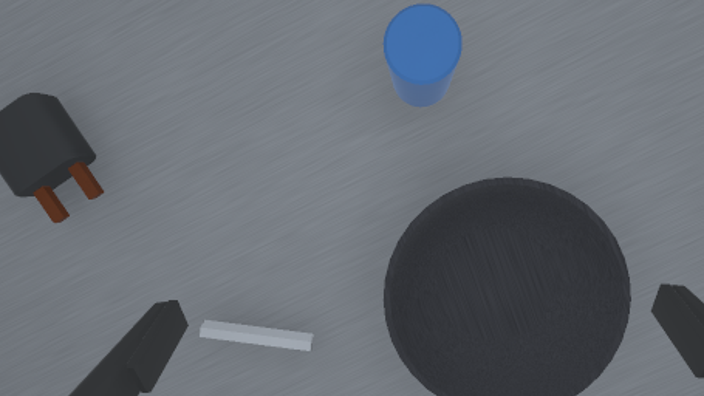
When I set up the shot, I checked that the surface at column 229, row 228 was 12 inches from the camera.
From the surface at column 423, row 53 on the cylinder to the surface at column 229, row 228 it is 7 inches.
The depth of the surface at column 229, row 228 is 12 inches.
